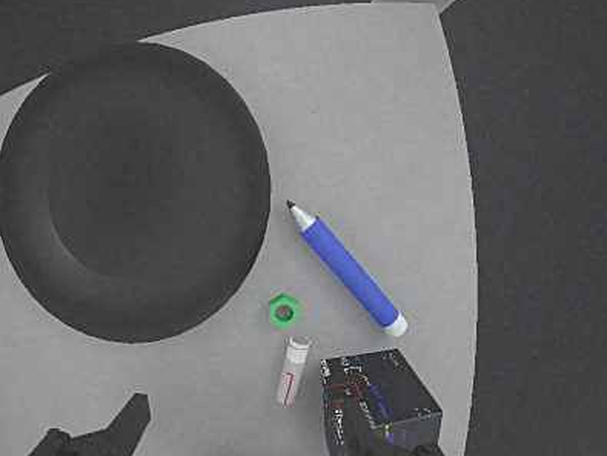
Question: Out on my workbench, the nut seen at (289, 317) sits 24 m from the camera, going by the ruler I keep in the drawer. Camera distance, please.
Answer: 24 m can't be right. It looks like about 24.1 centimeters.

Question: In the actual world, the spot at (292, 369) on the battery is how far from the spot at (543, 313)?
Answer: 134.7 centimeters

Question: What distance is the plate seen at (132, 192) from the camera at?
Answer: 22 centimeters

